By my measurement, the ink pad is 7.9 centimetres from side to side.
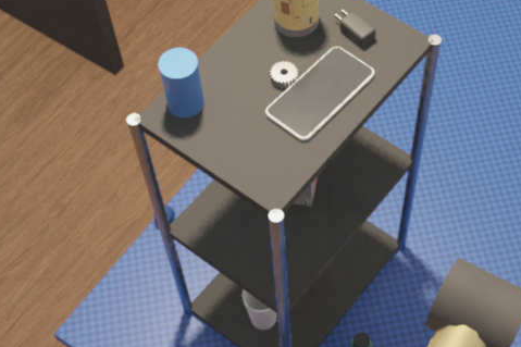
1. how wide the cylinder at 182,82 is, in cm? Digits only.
4.8
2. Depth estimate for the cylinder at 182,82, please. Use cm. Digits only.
119.6
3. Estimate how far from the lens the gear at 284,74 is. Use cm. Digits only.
129.9
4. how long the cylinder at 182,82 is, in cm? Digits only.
9.6
